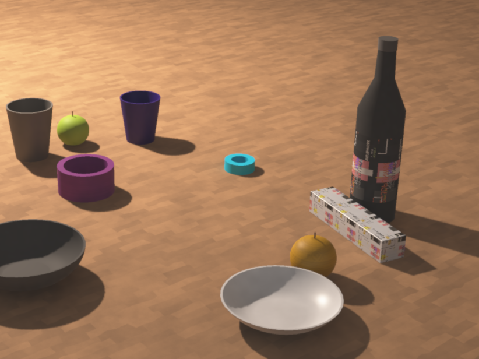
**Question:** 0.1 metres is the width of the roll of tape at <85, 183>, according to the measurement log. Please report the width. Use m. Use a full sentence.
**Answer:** The span of the roll of tape at <85, 183> from edge to edge is 0.1 metres.

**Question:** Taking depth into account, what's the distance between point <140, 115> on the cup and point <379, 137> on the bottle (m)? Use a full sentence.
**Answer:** The straight-line distance between point <140, 115> on the cup and point <379, 137> on the bottle is 0.5 metres.

